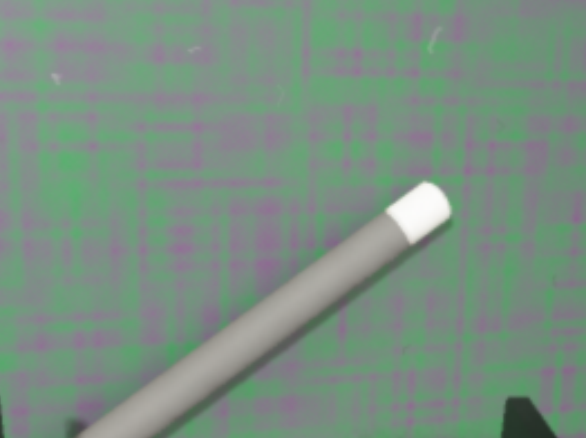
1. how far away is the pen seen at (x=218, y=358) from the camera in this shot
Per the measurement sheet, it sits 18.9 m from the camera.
Roughly 18.9 cm. The 18.9 m figure must have the wrong number or unit.
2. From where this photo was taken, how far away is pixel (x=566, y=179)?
21.9 cm
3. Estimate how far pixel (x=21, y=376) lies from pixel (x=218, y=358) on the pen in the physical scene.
4 cm
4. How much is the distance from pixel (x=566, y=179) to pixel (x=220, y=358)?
9 cm
